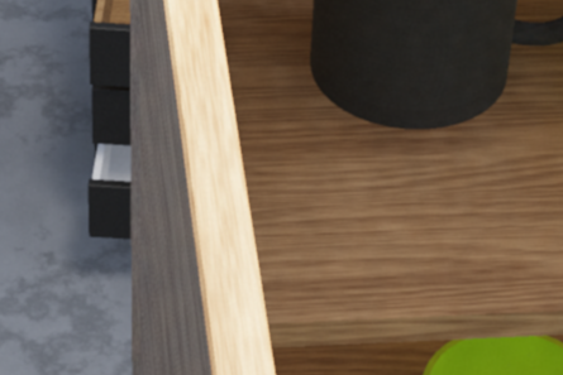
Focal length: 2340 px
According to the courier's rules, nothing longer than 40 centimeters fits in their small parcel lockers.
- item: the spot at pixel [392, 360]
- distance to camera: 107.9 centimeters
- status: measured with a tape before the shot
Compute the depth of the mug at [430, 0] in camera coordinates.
83.9 centimeters.

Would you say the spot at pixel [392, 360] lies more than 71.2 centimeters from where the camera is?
Yes.

